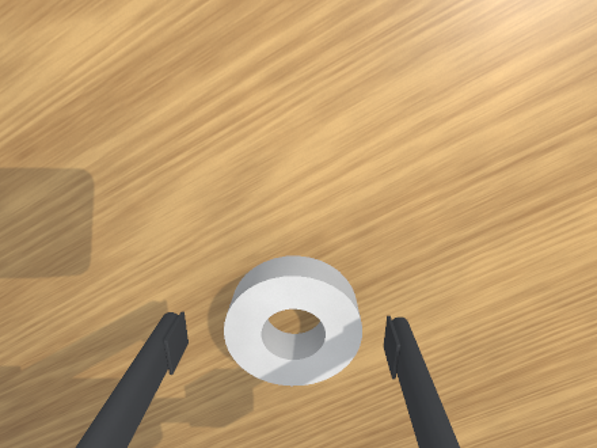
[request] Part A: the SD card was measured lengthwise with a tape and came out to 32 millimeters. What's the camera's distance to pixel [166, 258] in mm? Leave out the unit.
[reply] 171
